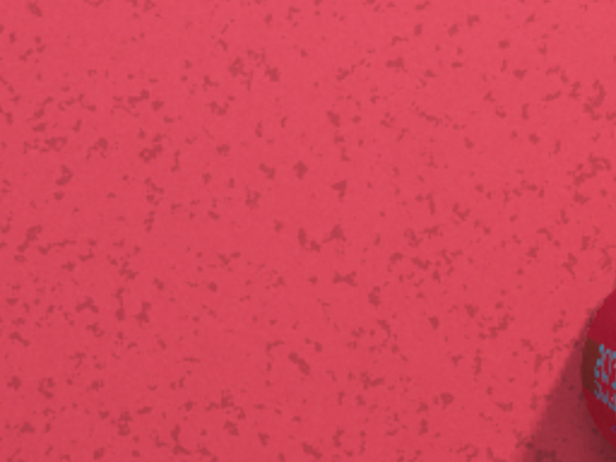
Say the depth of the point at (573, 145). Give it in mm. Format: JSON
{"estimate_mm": 273}
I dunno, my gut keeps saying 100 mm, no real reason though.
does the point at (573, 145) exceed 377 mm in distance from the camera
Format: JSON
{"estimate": false}
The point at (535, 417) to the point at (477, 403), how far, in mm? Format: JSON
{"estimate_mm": 15}
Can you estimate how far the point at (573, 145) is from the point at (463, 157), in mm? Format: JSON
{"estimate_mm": 26}
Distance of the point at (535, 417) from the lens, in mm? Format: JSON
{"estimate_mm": 277}
